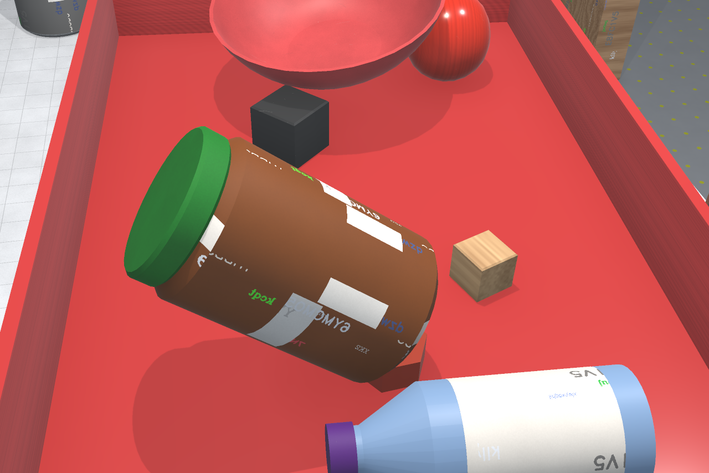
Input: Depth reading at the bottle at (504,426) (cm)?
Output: 39.1 centimetres
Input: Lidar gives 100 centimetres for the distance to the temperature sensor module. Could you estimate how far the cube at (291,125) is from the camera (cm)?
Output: 61.8 centimetres
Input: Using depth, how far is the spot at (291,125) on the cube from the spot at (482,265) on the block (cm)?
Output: 18.8 centimetres
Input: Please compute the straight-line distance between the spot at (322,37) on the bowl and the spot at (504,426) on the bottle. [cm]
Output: 42.6 centimetres
